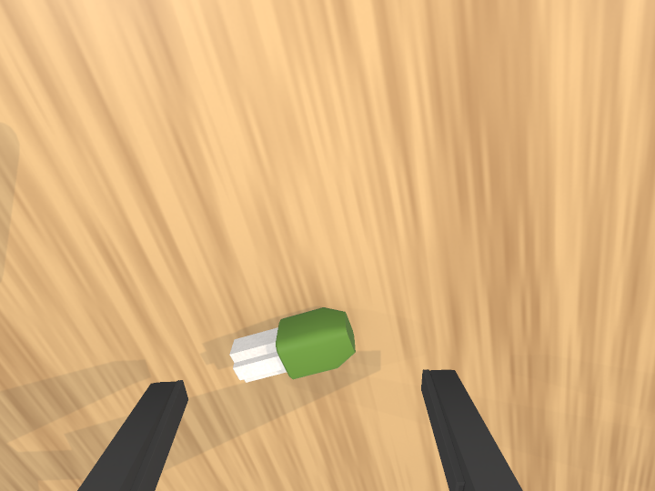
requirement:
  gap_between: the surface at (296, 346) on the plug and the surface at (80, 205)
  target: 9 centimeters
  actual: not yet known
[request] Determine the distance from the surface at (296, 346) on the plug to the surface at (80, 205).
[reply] Roughly 6.9 centimeters.
